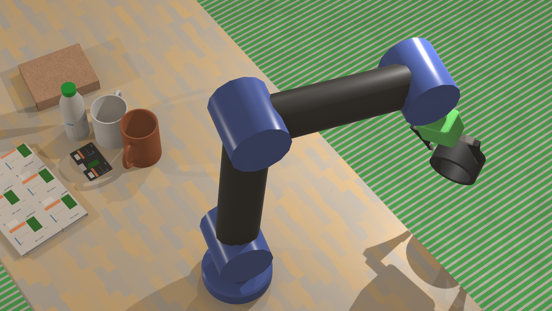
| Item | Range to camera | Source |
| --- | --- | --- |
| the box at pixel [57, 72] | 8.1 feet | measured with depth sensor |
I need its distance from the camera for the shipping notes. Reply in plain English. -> I'll go with the given 8.1 feet.
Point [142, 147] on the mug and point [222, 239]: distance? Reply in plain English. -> 1.1 feet
